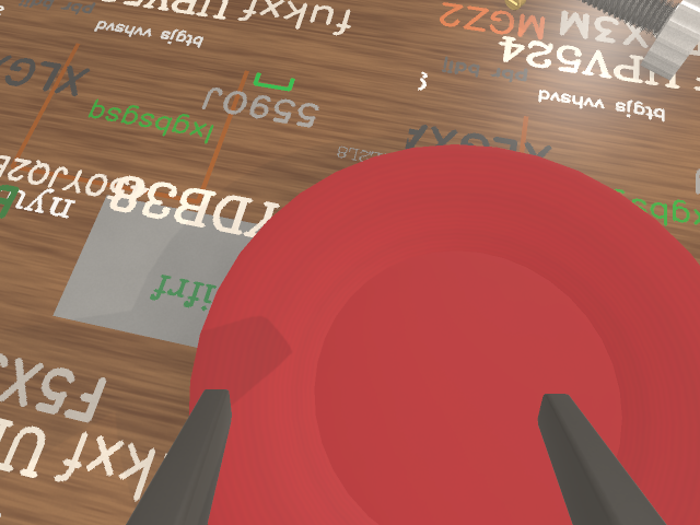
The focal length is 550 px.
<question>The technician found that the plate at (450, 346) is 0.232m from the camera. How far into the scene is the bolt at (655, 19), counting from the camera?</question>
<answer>0.271m from the camera.</answer>
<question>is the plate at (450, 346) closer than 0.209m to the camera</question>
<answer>nope</answer>
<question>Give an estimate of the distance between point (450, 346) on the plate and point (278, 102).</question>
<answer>It comes to 0.155m.</answer>
